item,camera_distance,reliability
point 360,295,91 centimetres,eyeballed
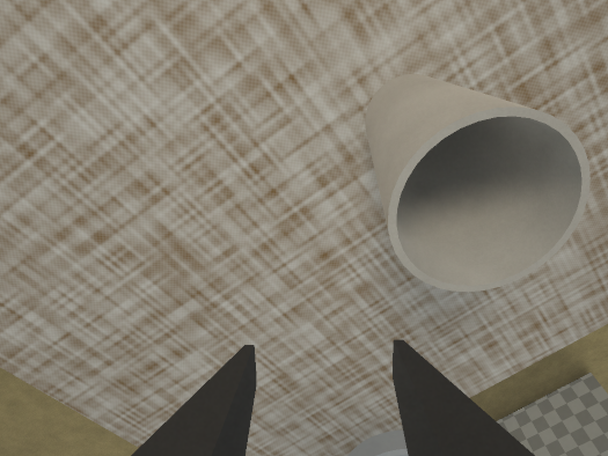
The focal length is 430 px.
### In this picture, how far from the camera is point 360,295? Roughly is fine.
30 centimetres.

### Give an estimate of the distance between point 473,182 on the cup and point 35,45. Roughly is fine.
22 centimetres.

